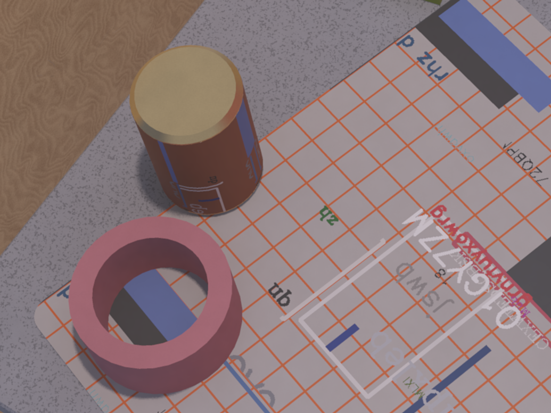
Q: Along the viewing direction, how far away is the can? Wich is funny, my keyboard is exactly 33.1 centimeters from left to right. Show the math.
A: Real span ≈ 7.2 cm
Endpoints: (147, 150), (249, 109)
Apparent span = √((249 - 147)² + (150 - 109)²) = 110 px
Focal length ≈ 1550 px
Depth = focal length × real span / apparent span = 1550 × 7.2 / 110 = 101.5 cm
